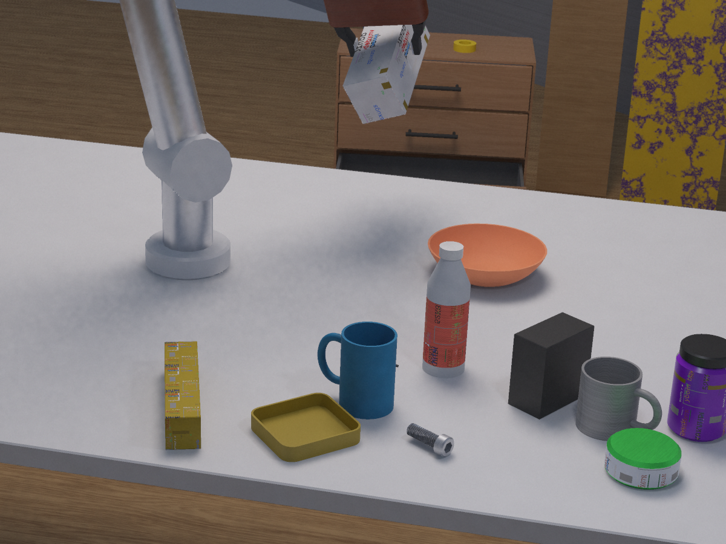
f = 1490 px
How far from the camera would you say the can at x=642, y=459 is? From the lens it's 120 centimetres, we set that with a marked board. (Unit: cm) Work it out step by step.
Distance from the camera = 120.0 cm, as given
No estimate is needed, so the answer is 120.0 cm.
